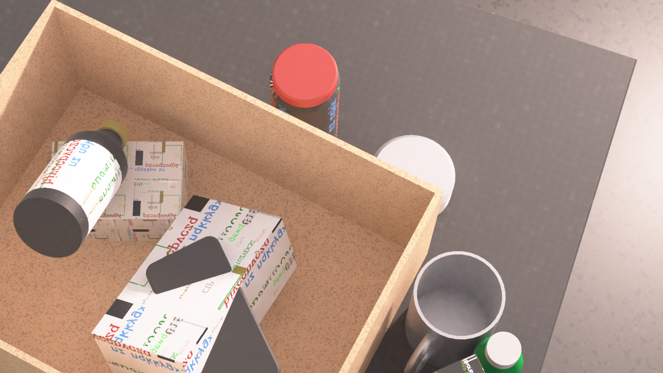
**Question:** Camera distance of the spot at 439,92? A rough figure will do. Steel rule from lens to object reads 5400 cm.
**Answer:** Roughly 142 cm. The 5400 cm figure must have the wrong number or unit.

